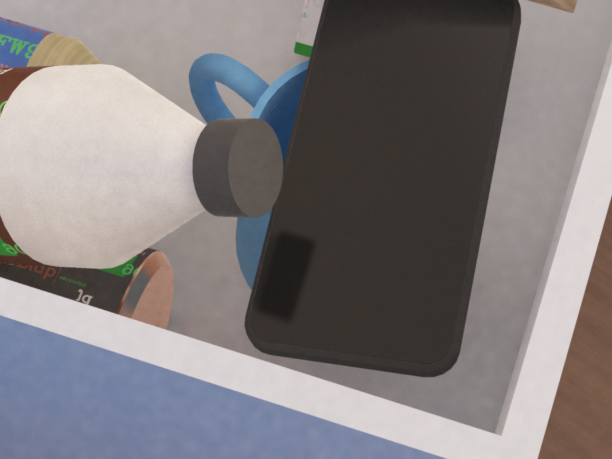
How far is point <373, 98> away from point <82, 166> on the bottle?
4.2 inches

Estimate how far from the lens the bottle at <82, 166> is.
18 inches

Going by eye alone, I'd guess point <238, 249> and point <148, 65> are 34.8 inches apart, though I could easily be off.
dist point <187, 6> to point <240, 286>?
5.8 inches

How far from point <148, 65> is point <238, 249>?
6 inches

